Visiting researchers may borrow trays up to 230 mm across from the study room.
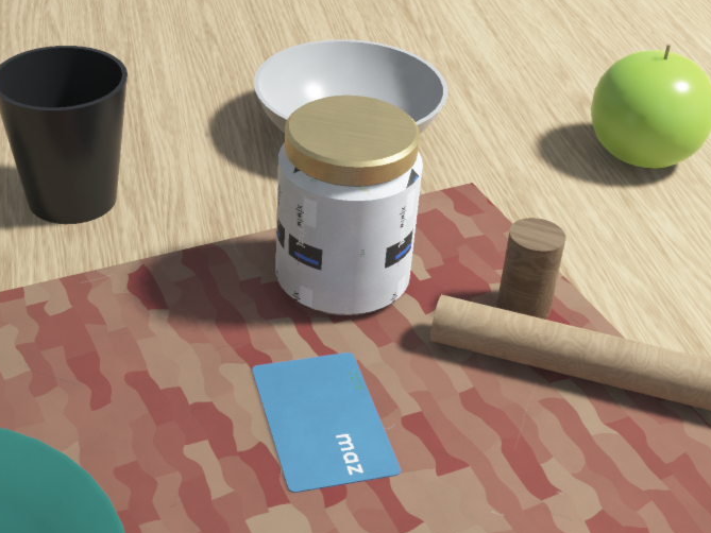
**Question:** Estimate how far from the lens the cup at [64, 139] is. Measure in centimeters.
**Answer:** 63.4 cm

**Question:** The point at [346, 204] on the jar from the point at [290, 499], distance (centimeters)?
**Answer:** 14.9 cm

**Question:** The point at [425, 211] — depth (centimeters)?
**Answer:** 70.9 cm

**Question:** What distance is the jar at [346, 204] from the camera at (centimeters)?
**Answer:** 57.4 cm

